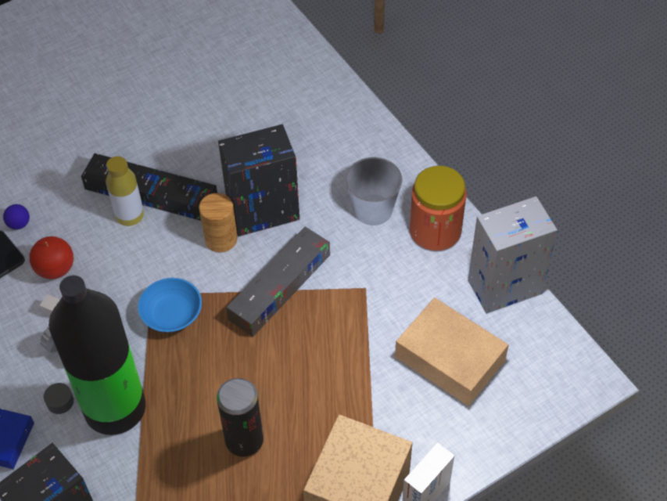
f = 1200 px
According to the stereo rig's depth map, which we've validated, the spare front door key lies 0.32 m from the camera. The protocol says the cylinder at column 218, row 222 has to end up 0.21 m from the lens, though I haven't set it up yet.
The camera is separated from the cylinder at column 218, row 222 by 1.78 m.
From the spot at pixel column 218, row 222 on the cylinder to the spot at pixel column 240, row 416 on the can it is 0.35 m.
